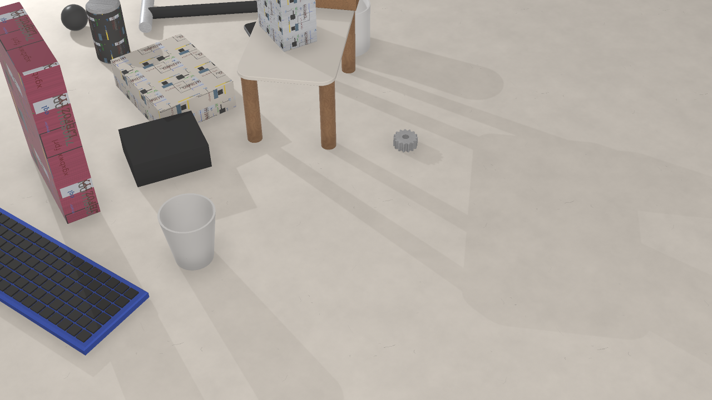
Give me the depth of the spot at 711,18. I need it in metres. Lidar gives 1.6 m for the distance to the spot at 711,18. The camera is 1.6 m from the spot at 711,18.
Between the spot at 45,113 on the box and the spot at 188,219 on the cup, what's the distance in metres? It comes to 0.22 m.
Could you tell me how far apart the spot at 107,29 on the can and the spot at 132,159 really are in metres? It comes to 0.31 m.
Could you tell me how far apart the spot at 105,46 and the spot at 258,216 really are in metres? It comes to 0.46 m.
